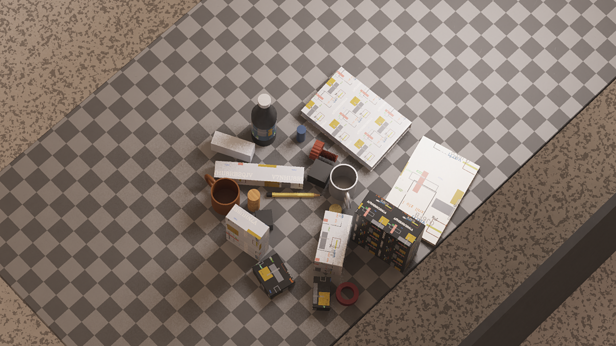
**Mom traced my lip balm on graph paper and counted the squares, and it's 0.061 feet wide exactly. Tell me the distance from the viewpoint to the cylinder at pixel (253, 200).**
approximately 13.1 feet

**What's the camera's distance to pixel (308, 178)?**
approximately 13.4 feet

